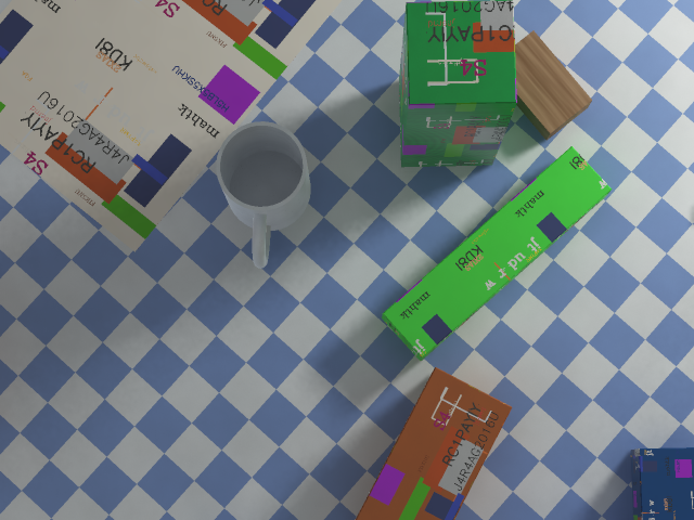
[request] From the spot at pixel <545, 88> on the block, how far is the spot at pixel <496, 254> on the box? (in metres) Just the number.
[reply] 0.14
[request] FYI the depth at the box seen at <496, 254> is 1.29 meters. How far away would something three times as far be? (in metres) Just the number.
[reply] 3.87
